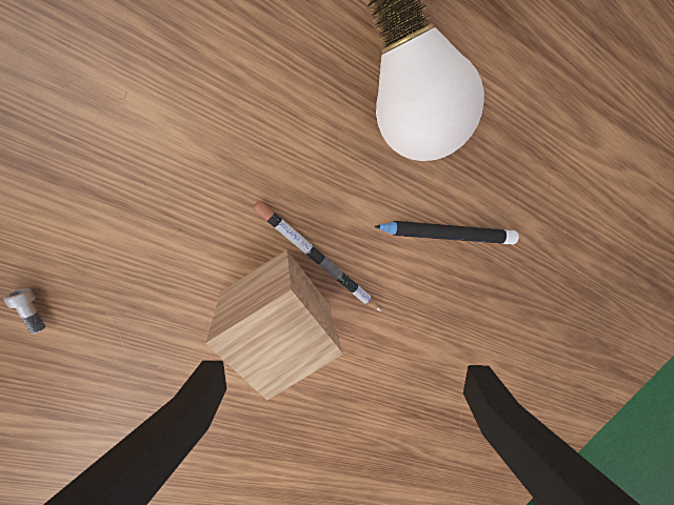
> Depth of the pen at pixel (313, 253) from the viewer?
210 millimetres
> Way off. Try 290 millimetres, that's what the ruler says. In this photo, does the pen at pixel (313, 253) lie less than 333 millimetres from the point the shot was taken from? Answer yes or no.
Yes
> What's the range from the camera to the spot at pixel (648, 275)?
389 millimetres
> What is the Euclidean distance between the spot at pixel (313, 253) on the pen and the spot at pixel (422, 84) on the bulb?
155 millimetres
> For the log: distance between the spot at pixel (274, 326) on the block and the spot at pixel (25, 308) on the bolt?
204 millimetres
